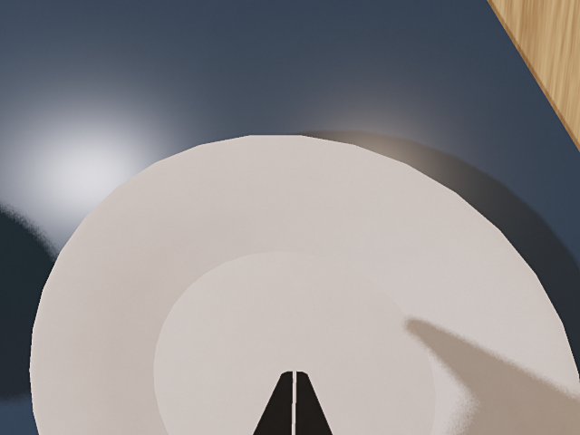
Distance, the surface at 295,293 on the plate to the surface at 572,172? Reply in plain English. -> Close to 100 mm.
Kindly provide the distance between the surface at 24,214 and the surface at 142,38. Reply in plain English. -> My estimate is 87 mm.
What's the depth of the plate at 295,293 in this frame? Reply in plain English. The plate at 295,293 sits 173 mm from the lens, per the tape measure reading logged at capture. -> It's 173 mm away.
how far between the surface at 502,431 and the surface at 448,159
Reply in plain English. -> 92 mm
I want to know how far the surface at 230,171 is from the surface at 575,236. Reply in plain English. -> Straight line: 115 mm.
